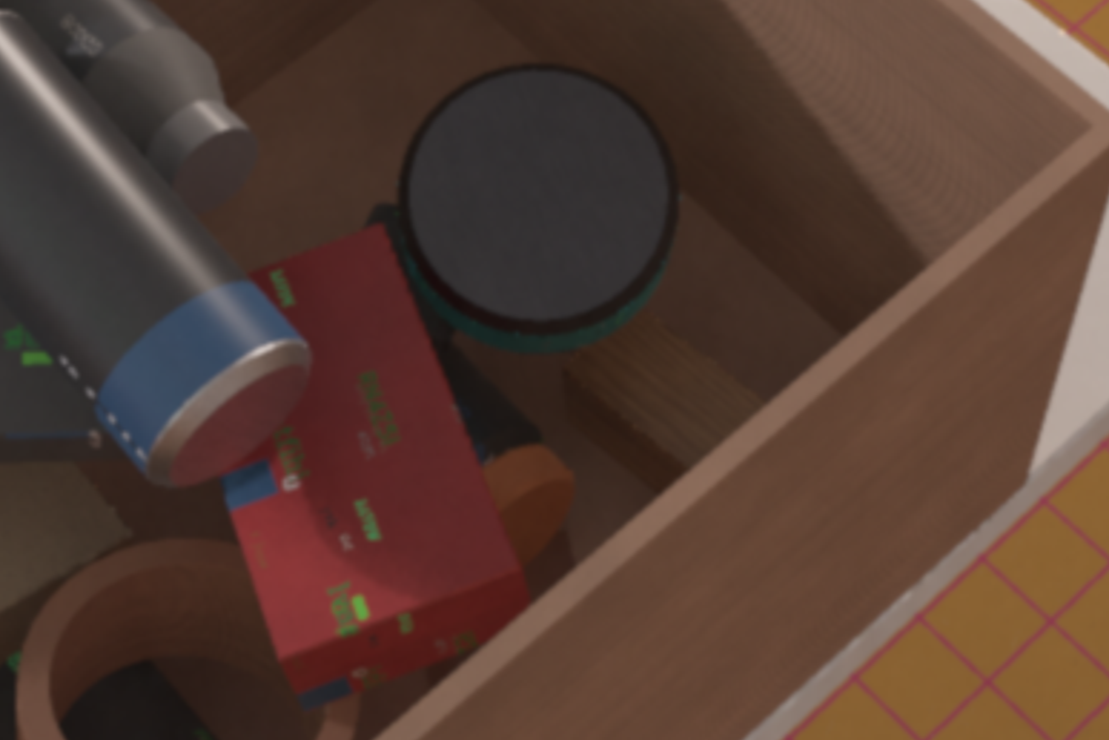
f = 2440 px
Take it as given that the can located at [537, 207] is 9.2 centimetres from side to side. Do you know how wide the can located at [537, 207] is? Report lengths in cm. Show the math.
Real size = 9.2 cm, as given
So the width is 9.2 cm.
